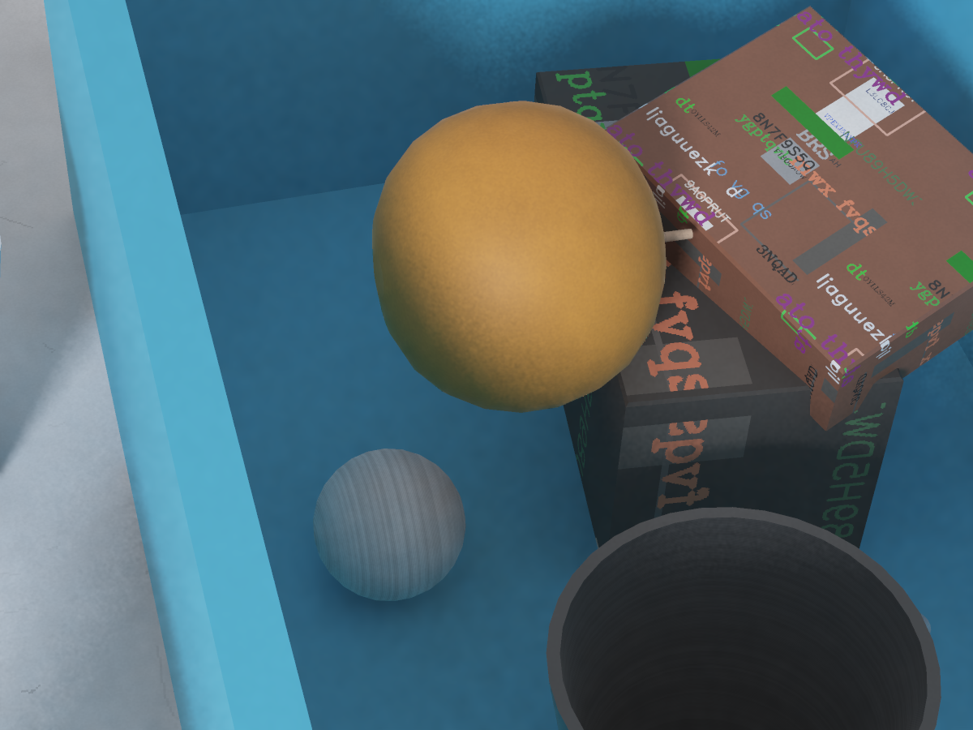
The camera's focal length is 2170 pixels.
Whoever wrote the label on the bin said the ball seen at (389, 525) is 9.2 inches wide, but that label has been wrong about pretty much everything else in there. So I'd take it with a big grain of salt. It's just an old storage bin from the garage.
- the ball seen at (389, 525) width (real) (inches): 1.5
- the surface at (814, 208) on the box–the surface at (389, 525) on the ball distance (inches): 5.3
